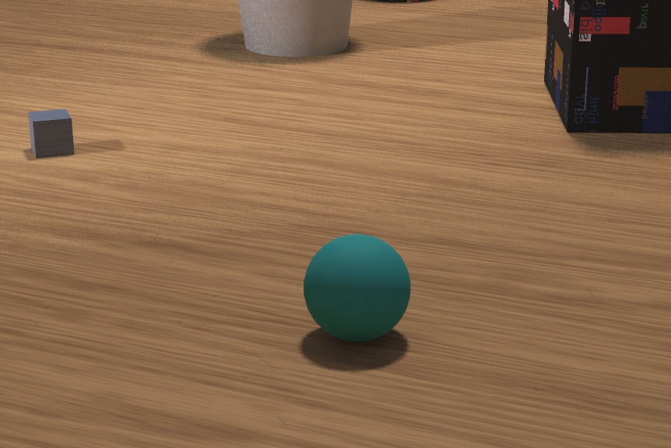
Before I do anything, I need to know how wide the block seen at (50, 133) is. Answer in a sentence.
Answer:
In reality, the block seen at (50, 133) is 1.8 cm wide.
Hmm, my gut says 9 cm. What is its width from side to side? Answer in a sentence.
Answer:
The true width of the block seen at (50, 133) is 1.8 cm.
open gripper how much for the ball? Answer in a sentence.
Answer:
Edge to edge, the ball spans 3.2 cm.
